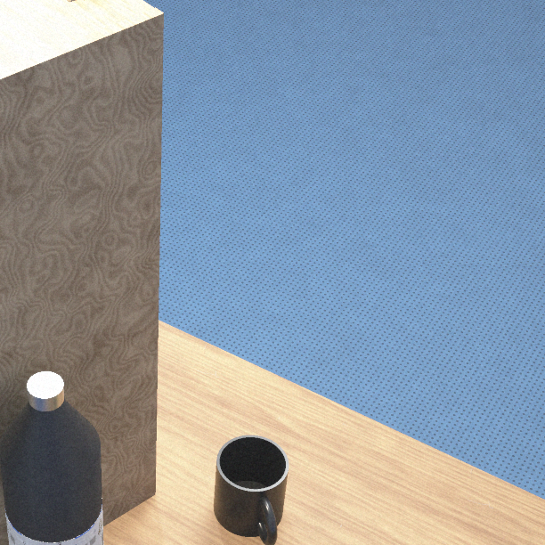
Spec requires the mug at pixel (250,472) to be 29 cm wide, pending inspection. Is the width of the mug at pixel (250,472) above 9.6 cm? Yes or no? No.
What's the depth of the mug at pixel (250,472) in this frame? Around 132.4 cm.
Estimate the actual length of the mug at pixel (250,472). Around 10.3 cm.
